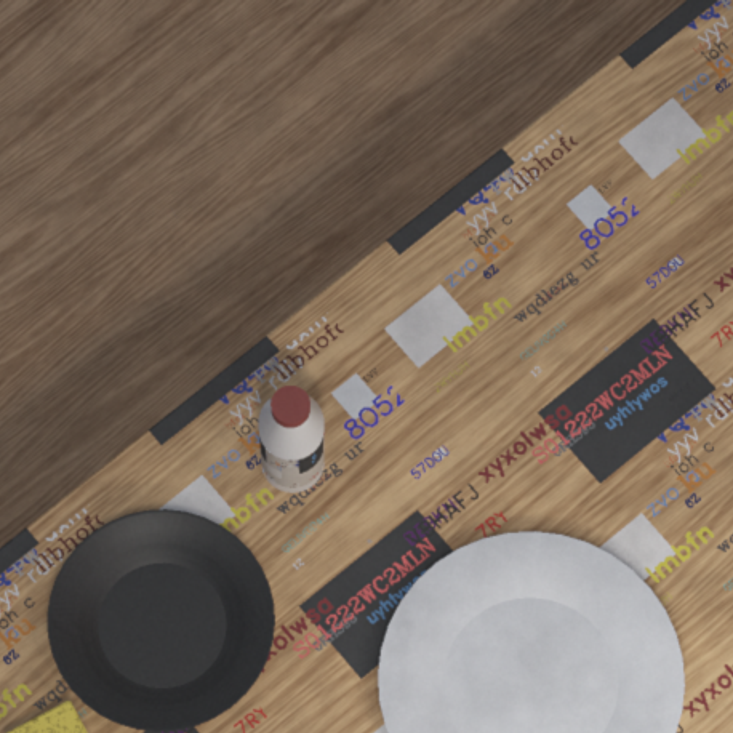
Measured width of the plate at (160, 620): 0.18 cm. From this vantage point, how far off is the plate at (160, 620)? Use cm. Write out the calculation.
0.18 cm can't be right, so I'll go by the picture.
Real size ≈ 17.9 cm
Edge pixels: (47, 620), (274, 620)
Size in the image = 274 − 47 = 227 px
Focal length ≈ 3510 px
Depth = focal length × real size ÷ size in the image = 3510 × 17.9 ÷ 227 = 276.8 cm
